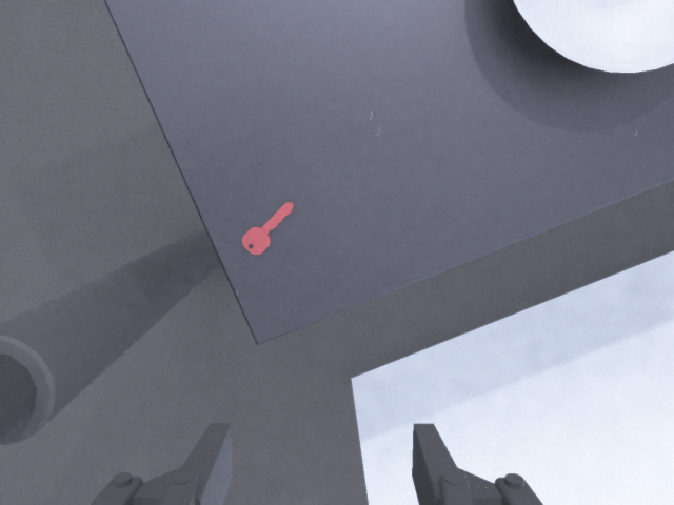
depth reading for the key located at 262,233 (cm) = 42.1
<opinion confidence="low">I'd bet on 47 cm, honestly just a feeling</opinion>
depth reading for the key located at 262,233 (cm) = 42.1
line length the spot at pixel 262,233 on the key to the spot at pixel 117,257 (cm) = 83
